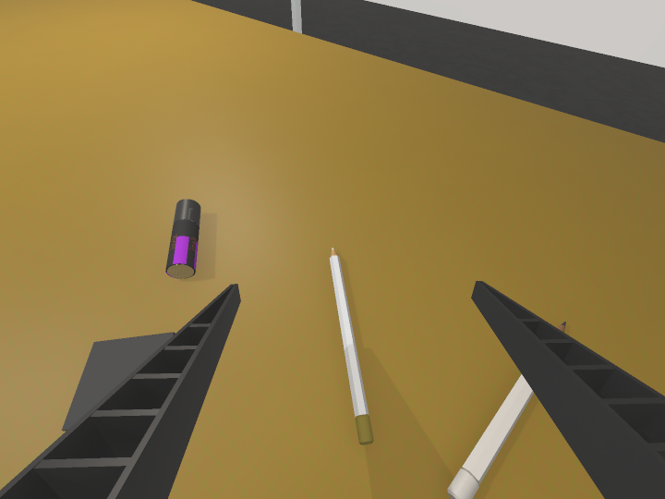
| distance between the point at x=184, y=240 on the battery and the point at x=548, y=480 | 25 cm |
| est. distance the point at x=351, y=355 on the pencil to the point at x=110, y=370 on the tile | 14 cm |
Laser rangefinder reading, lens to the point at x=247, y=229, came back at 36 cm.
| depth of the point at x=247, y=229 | 36 cm |
